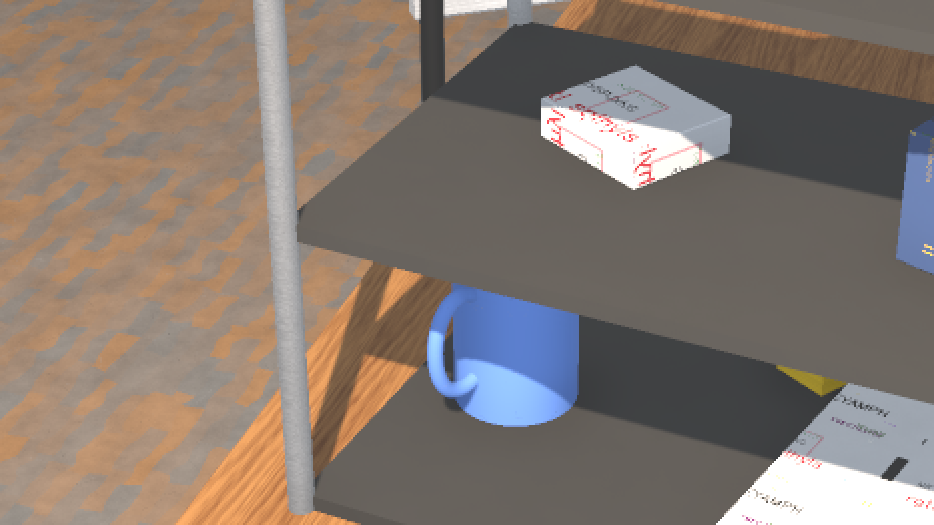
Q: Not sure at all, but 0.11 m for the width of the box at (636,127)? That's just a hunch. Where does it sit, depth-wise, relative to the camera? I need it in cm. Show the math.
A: True span ≈ 9.5 cm
Opposite edges: (564, 90), (703, 163)
Span in the image = √((703 − 564)² + (163 − 90)²) = 157 px
Focal length ≈ 2140 px
Distance = focal length × true span ÷ span in the image = 2140 × 9.5 ÷ 157 = 129.5 cm
